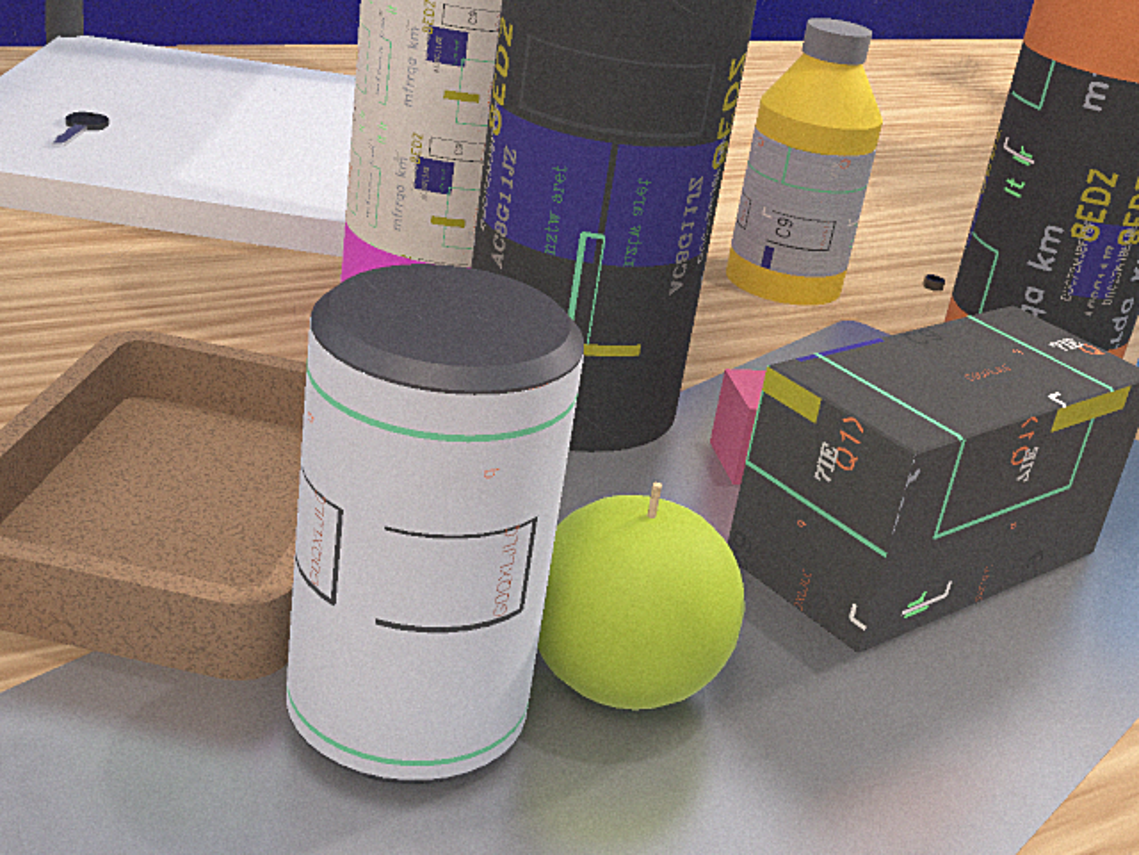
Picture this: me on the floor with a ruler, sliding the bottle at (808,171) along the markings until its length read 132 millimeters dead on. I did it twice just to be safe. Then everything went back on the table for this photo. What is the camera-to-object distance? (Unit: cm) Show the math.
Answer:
True size ~ 13.2 cm (your figure)
Endpoints: (780, 302), (840, 22)
Size in pixels = sqrt((840 - 780)**2 + (302 - 22)**2) = 286 px
Focal length ~ 1500 px
Distance from the camera = focal length * true size / size in pixels = 1500 * 13.2 / 286 = 69.2 cm
